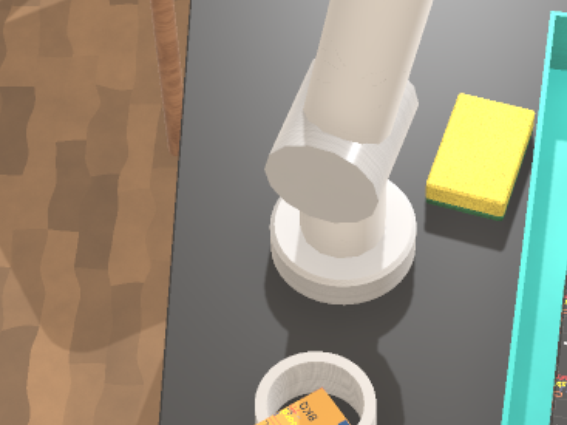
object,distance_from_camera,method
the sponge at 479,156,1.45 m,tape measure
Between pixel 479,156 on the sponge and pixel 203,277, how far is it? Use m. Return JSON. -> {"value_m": 0.22}
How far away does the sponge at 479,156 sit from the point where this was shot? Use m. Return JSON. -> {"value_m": 1.45}
